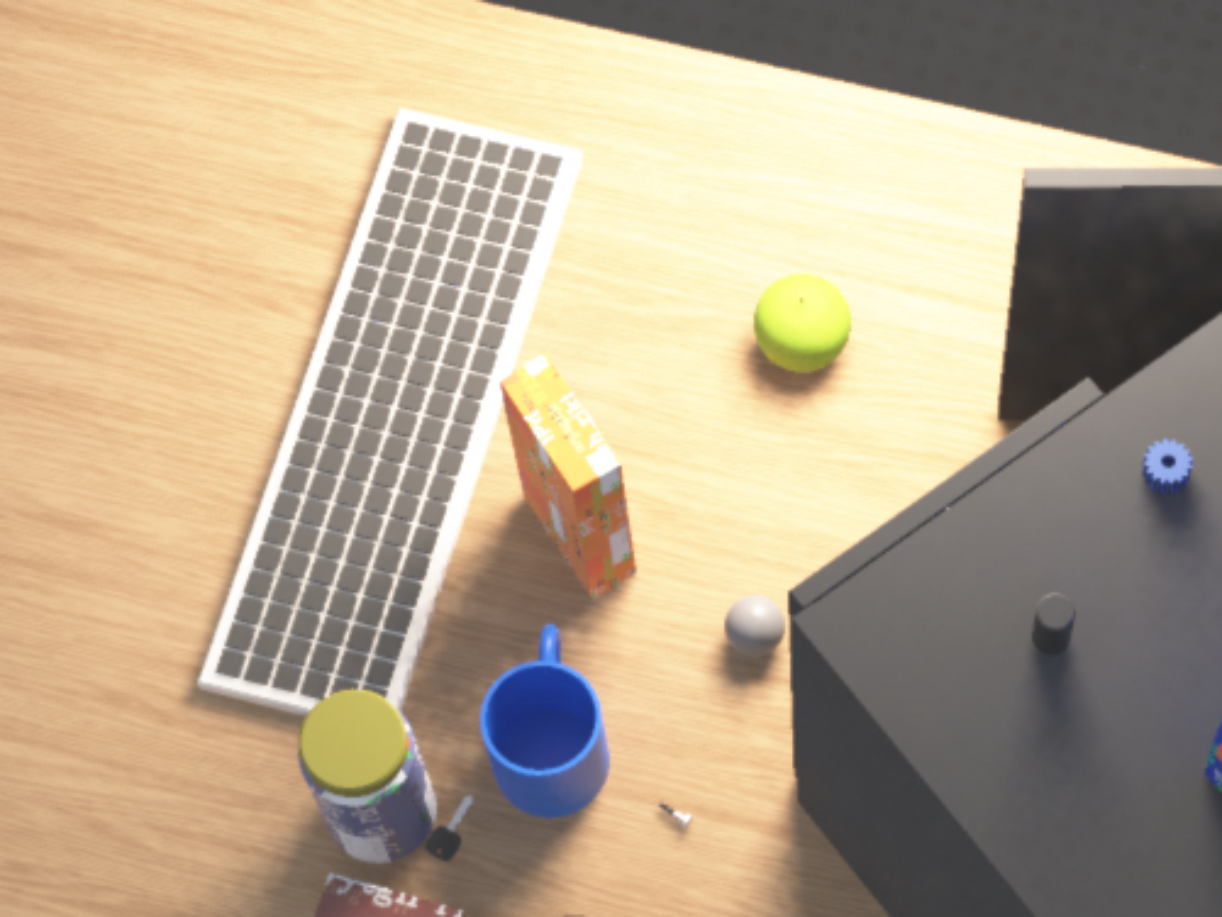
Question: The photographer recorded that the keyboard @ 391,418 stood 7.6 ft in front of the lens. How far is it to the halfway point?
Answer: 3.8 ft

